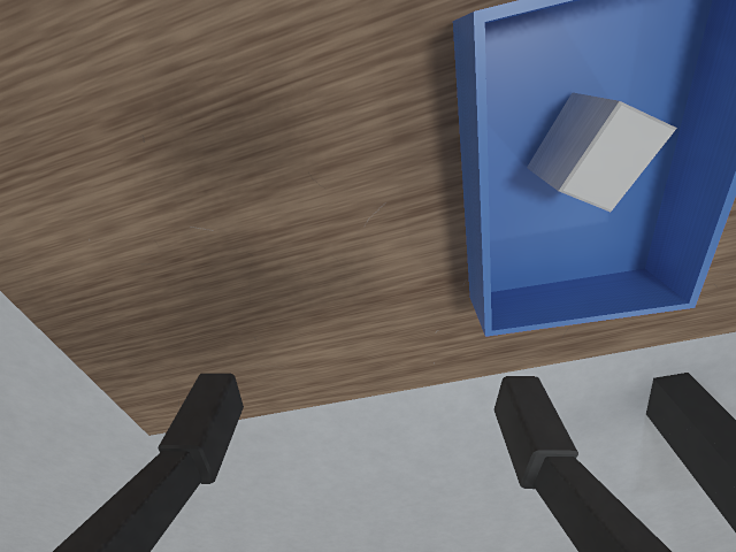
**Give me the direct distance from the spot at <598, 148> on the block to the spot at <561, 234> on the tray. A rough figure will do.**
8 cm

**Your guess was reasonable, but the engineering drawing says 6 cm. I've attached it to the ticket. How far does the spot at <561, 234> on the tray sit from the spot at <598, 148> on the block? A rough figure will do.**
6 cm

